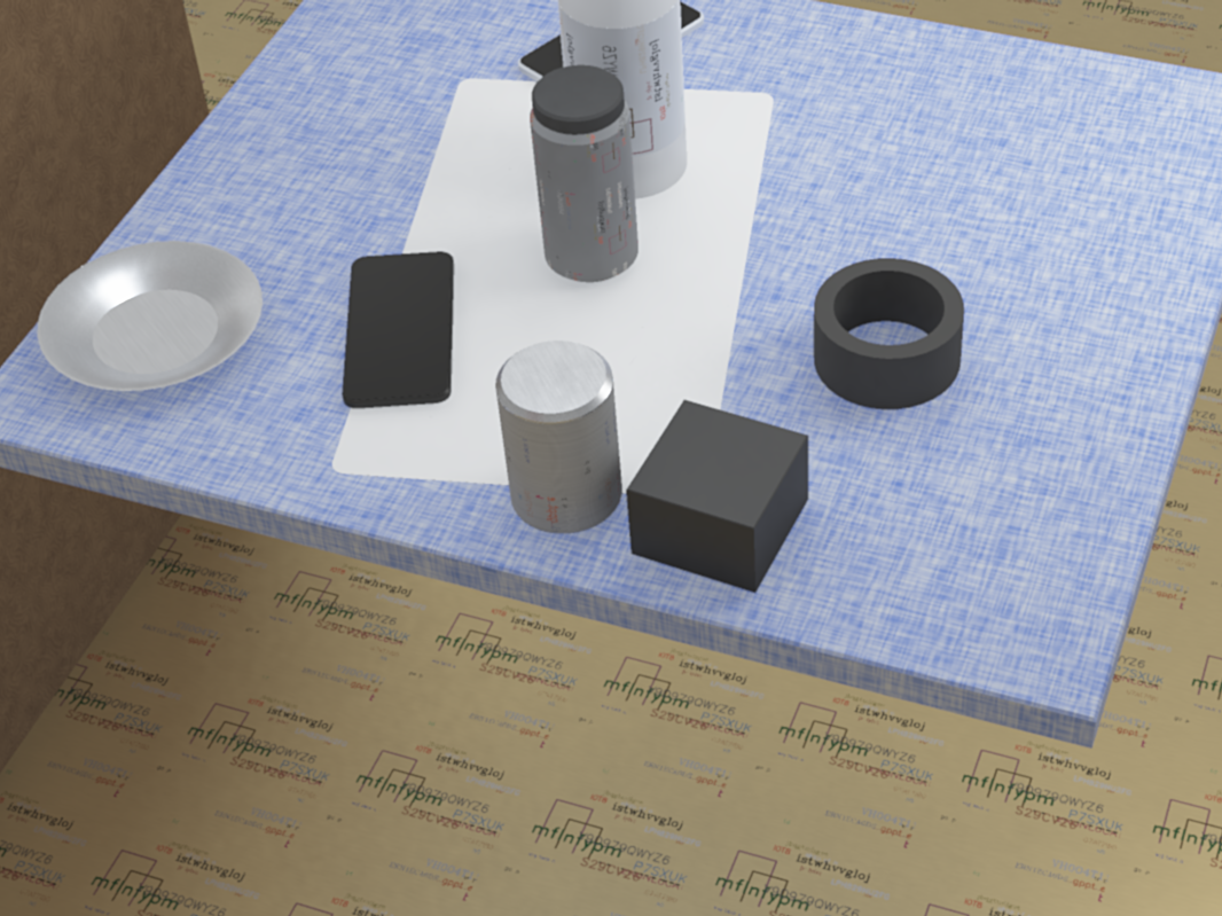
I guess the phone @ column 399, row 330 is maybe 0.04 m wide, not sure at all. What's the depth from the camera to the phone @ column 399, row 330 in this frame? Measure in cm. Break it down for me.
Real size ≈ 7.5 cm
Opposite edges: (347, 328), (452, 331)
Apparent size = √((452 - 347)² + (331 - 328)²) = 105 px
Focal length ≈ 2260 px
Depth = focal length · real size / apparent size = 2260 · 7.5 / 105 = 161.4 cm
